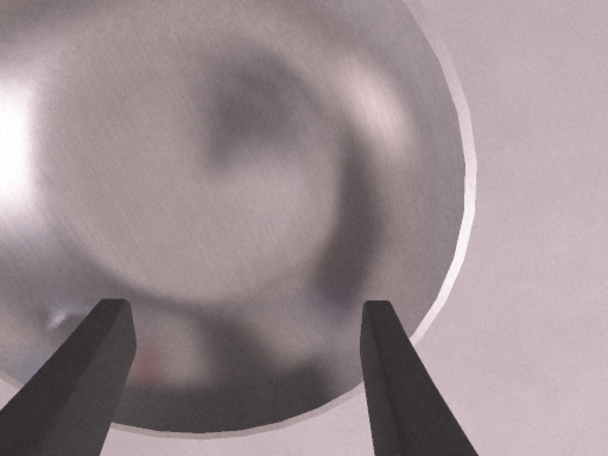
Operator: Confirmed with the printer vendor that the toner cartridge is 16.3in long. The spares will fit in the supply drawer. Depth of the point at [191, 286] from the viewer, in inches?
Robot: I'd say 7.5in.
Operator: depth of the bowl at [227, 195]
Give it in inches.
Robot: Estimated at 6.9in.
